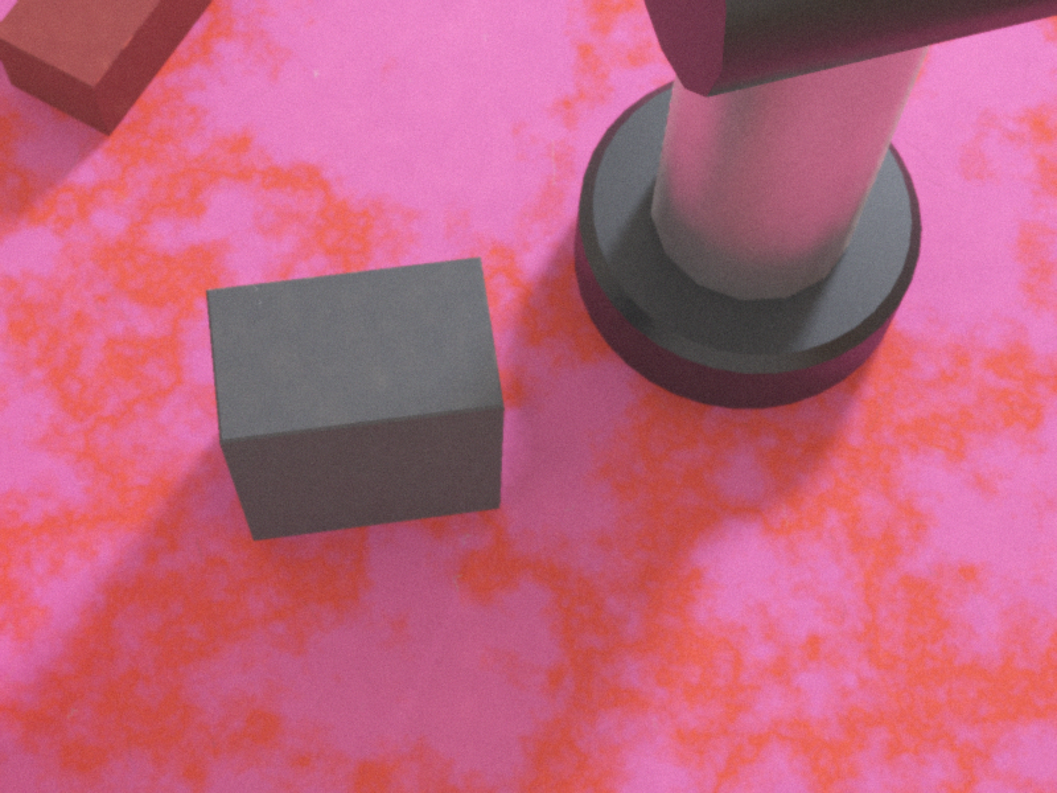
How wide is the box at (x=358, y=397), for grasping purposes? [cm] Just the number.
7.1
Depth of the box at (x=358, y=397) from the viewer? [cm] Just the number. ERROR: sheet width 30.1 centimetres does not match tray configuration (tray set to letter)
47.2
